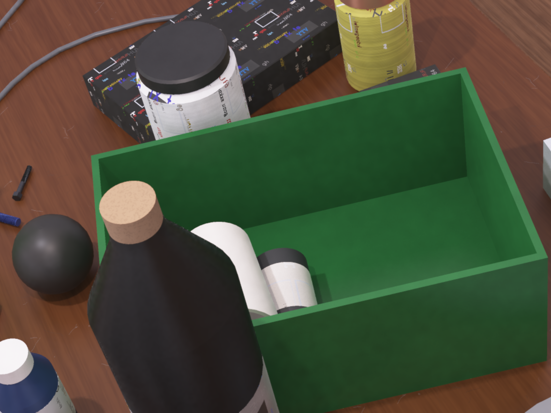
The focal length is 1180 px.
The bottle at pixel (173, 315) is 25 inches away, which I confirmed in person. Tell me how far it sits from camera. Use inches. 25 inches
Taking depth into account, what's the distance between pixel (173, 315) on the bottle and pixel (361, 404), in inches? 11 inches
